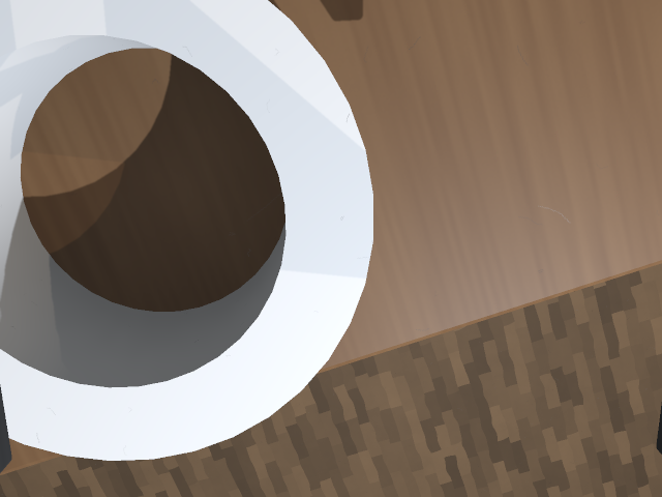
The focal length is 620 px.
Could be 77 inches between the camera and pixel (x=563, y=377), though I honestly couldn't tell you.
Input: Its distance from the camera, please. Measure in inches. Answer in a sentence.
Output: Seen from the camera, pixel (x=563, y=377) lies at a depth of 44.3 inches.
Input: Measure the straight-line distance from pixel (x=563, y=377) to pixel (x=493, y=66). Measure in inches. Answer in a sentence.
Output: Measured in 3D, the distance from pixel (x=563, y=377) to pixel (x=493, y=66) is 41.8 inches.
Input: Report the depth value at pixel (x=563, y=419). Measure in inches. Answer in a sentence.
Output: Measured from the camera, pixel (x=563, y=419) is 45.2 inches away.
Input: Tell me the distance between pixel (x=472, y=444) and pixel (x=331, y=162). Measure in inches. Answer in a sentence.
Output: The segment joining pixel (x=472, y=444) and pixel (x=331, y=162) has a length of 44.1 inches.
